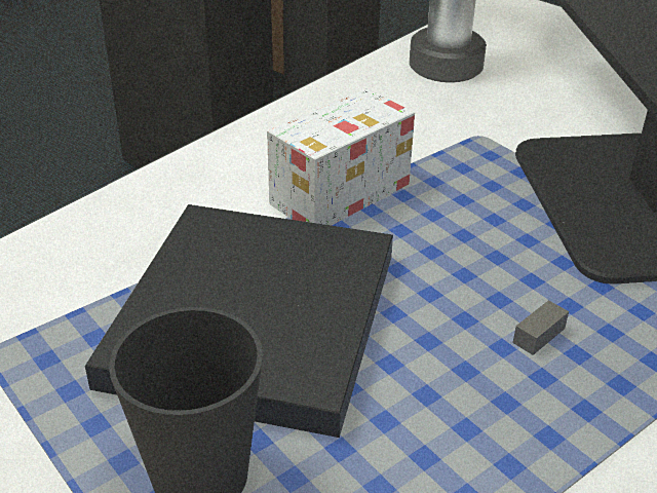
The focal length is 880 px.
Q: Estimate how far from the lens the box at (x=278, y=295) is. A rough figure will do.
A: It's about 66cm away.
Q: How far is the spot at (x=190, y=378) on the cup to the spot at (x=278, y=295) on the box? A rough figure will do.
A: I get 13cm.
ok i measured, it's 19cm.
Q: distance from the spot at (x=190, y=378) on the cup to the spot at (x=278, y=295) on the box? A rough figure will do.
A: 19cm, as you mentioned.
